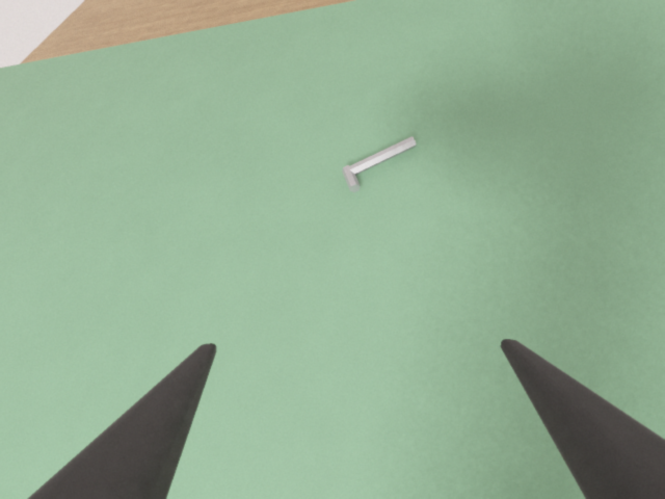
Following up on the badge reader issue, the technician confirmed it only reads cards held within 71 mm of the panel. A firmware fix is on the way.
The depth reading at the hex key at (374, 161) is 376 mm.
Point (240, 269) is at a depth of 369 mm.
